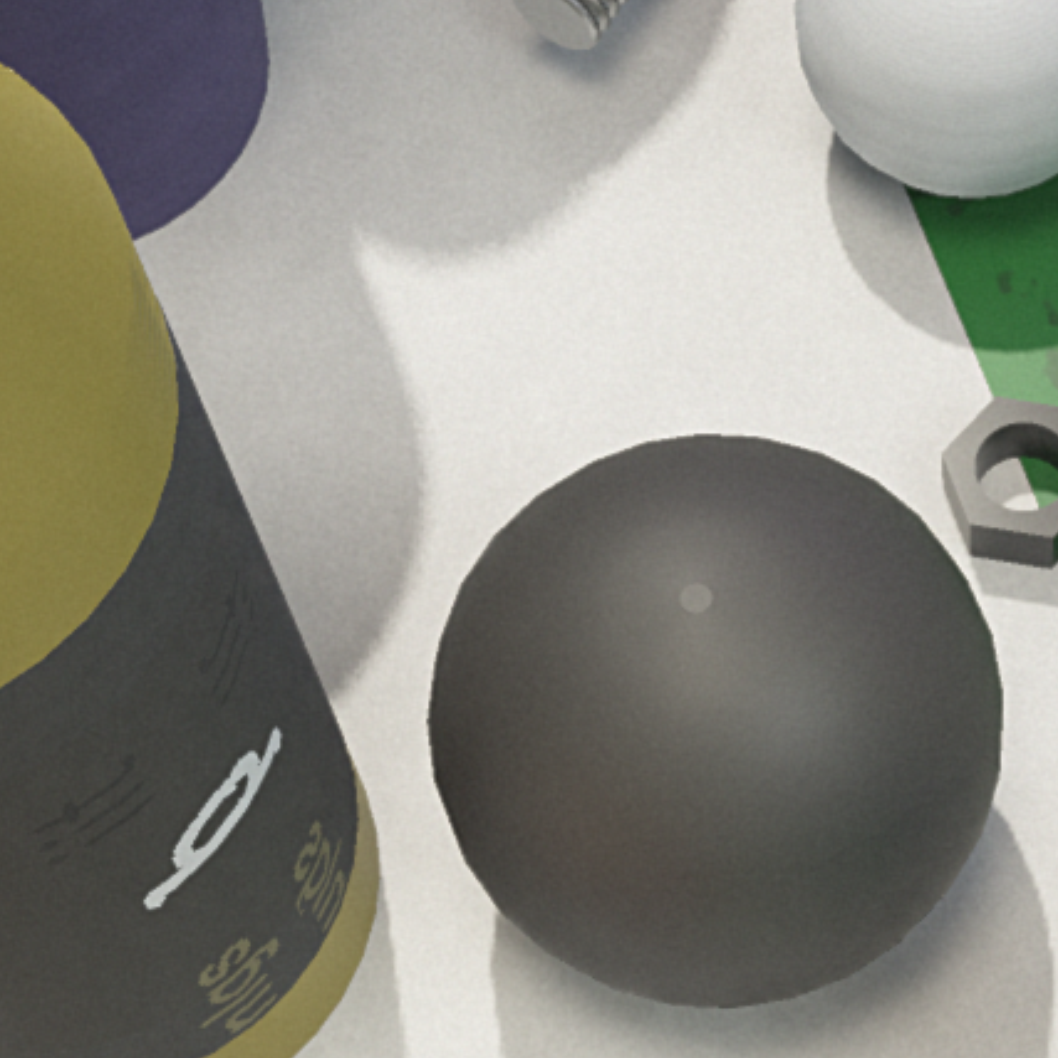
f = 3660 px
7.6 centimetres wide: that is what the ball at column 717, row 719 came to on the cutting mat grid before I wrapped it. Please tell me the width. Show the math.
True span ≈ 7.6 cm (from the question)
Answer: 7.6 cm
